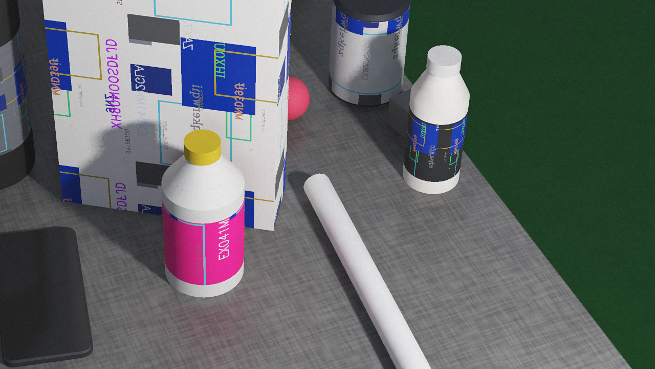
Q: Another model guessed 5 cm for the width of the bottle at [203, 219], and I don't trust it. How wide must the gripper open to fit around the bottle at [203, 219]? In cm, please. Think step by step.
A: Distance from the camera ≈ 126.7 cm
Edges: (162, 213), (244, 213)
Apparent span = 244 - 162 = 82 px
Focal length ≈ 1530 px
Actual span = distance from the camera · apparent span / focal length = 126.7 · 82 / 1530 = 6.8 cm
